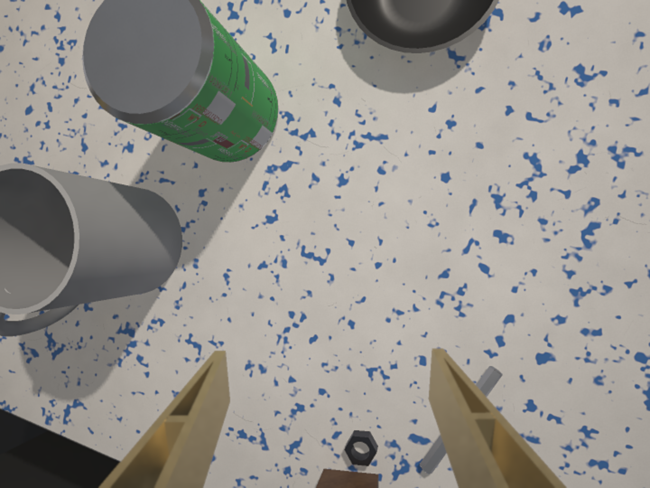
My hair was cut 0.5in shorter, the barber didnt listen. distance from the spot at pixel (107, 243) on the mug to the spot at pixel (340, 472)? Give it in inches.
About 8.5in.
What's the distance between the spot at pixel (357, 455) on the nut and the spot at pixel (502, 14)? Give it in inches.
They're about 12.2in apart.
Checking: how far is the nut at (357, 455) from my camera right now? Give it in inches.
Somewhere near 11.7in.
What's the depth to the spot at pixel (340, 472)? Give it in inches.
It's roughly 11.9in from the lens.
